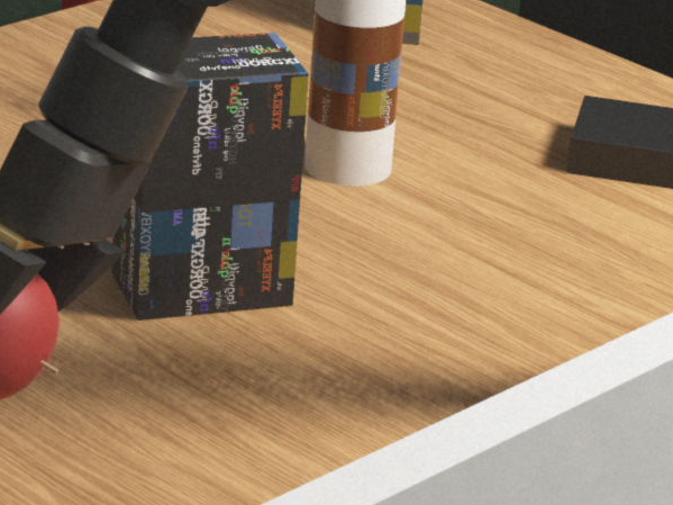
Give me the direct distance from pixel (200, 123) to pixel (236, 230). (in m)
0.08 metres or so.
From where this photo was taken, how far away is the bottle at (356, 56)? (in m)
Somewhere near 1.68 metres.
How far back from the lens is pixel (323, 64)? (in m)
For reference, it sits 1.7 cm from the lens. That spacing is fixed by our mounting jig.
About 1.7 metres, going by the photo. Is 1.7 cm a typo?
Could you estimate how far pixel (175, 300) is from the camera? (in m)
The depth is 1.53 metres.
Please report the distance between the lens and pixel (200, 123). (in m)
1.49 metres from the camera.
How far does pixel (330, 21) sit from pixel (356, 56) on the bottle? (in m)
It comes to 0.03 metres.
